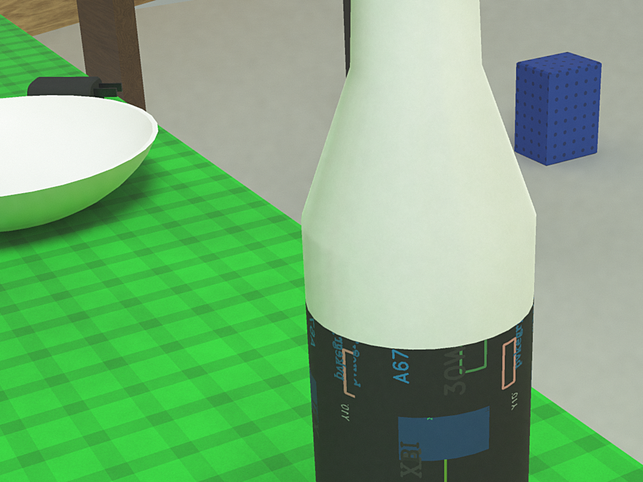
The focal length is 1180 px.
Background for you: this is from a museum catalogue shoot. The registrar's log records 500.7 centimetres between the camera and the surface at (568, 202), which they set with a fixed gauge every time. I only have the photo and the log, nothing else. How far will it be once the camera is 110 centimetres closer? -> 390.7 centimetres
